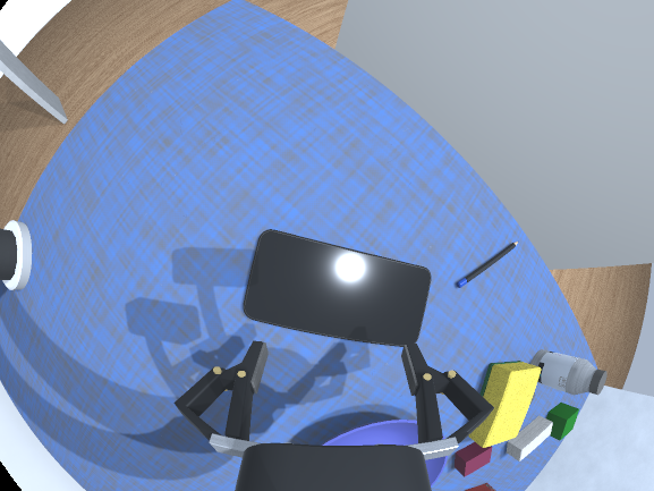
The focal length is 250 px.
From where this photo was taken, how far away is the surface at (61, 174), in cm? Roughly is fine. 18
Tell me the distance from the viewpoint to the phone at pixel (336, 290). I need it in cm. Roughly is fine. 21
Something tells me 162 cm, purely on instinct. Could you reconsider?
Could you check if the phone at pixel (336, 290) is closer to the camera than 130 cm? Yep
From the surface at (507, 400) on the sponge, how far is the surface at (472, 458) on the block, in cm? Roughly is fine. 9
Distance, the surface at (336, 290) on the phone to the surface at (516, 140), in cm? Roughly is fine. 56
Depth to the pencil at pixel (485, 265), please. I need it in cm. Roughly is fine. 23
